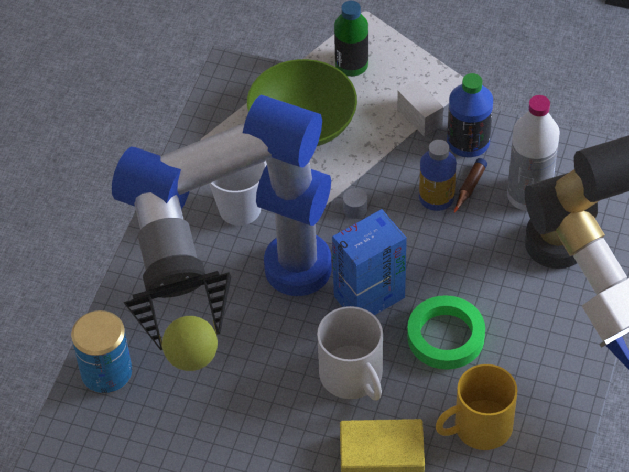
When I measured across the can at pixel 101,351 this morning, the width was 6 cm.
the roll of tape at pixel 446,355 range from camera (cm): 215
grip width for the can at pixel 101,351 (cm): 6
